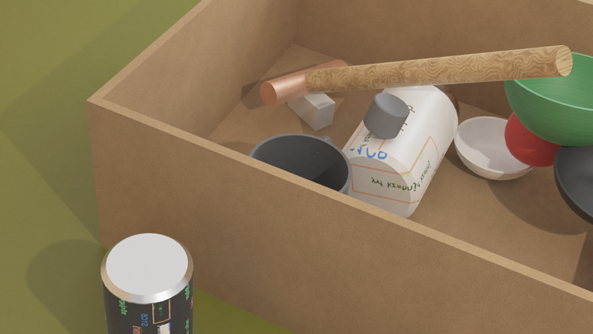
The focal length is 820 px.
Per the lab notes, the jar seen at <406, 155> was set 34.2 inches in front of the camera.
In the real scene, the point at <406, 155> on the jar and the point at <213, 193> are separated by 9.3 inches, point to point.
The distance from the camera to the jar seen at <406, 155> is 34.2 inches.
